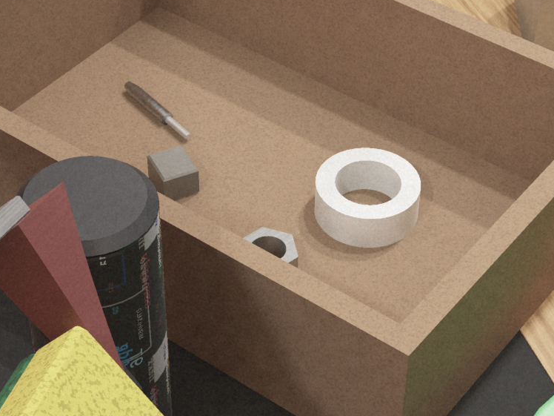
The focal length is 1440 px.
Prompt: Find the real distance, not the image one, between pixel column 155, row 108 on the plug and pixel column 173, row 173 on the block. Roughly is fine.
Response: 6 cm

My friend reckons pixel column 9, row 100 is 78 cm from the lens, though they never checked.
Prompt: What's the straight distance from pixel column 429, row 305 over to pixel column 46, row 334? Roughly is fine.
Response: 19 cm

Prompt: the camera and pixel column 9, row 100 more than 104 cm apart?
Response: no

